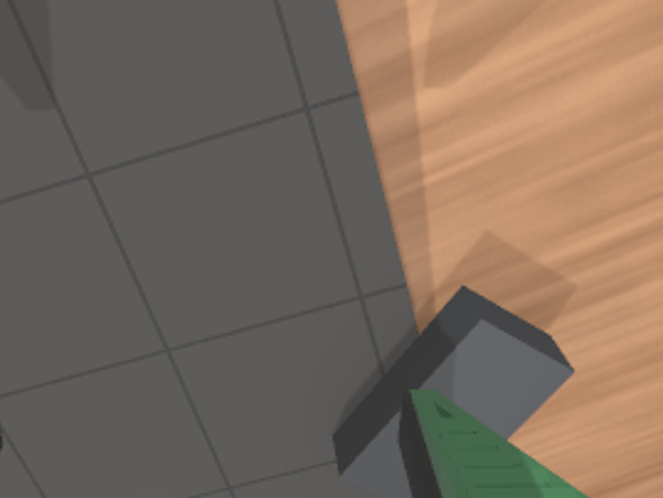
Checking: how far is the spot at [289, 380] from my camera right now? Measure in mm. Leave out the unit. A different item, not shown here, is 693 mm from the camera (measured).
212
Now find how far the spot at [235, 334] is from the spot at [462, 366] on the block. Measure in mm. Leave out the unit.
62
